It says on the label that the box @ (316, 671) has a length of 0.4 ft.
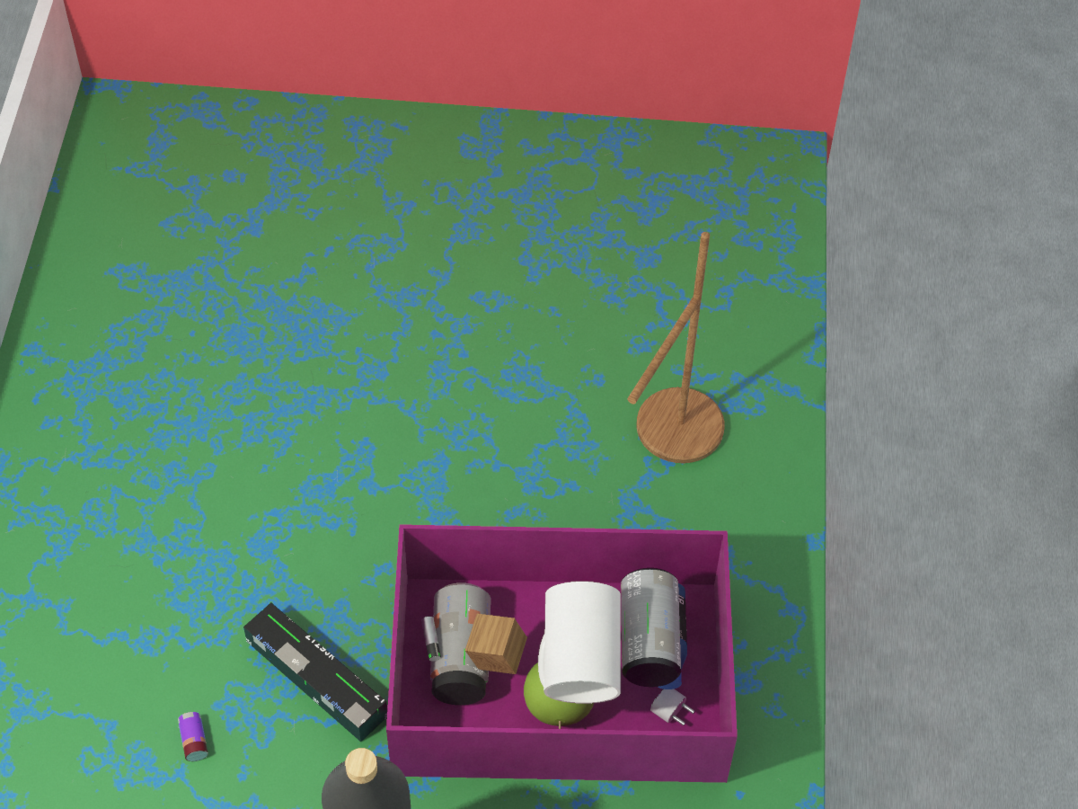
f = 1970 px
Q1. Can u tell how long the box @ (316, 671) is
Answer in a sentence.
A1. The span of the box @ (316, 671) along its longest direction is 0.4 ft.

